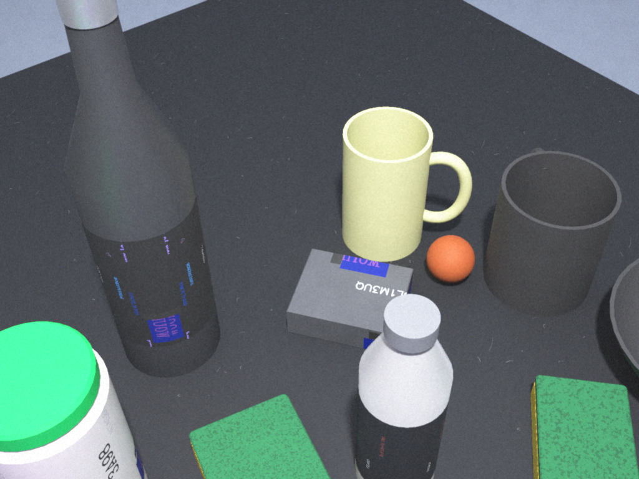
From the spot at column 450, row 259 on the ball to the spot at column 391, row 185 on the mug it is 8 cm.
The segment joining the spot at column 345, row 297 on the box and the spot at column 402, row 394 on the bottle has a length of 18 cm.
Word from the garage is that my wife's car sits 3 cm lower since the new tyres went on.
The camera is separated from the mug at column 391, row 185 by 60 cm.
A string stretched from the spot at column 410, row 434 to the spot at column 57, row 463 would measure 19 cm.
